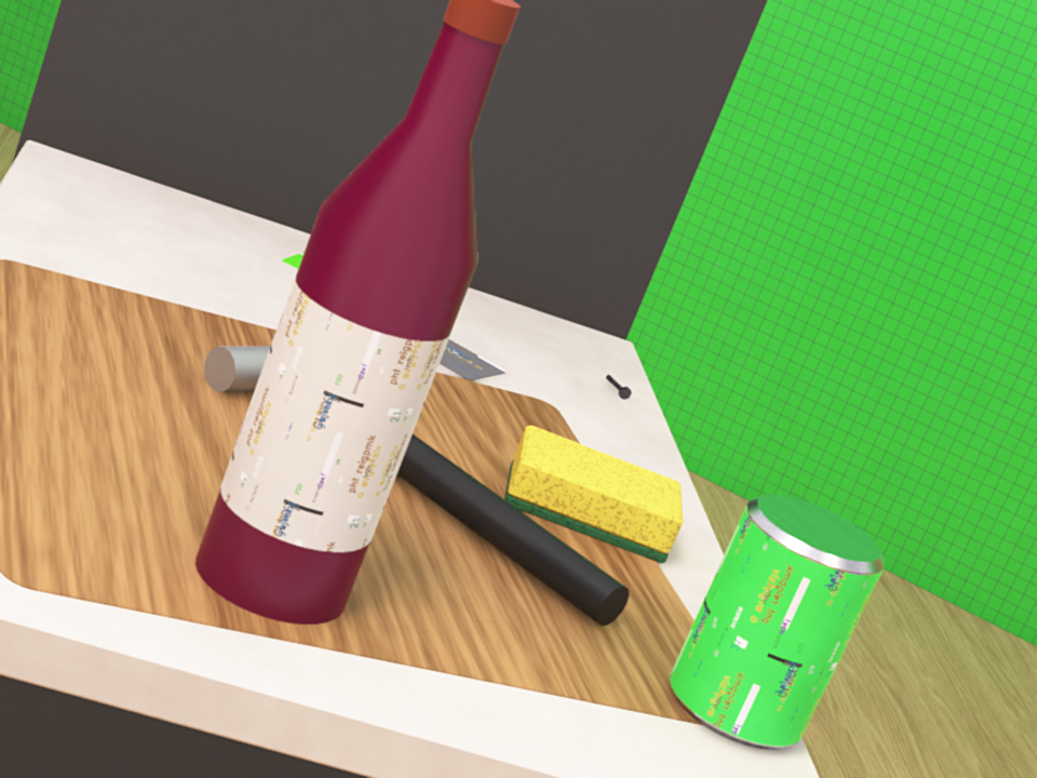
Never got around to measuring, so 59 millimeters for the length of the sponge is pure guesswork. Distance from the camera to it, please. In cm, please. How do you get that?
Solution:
Actual size ≈ 10.6 cm
Endpoints: (512, 463), (681, 527)
Apparent size = sqrt((681 - 512)^2 + (527 - 463)^2) = 181 px
Focal length ≈ 1940 px
Distance from the camera = focal length * actual size / apparent size = 1940 * 10.6 / 181 = 113.6 cm
